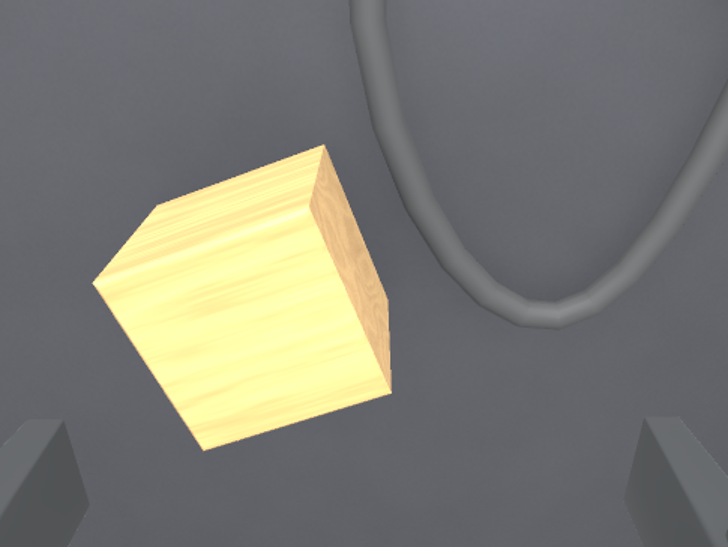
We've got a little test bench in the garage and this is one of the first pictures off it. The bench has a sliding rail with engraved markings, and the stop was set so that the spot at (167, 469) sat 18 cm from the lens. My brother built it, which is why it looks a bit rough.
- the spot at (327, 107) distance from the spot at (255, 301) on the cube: 5 cm
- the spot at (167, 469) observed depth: 18 cm
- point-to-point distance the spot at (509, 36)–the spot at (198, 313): 8 cm
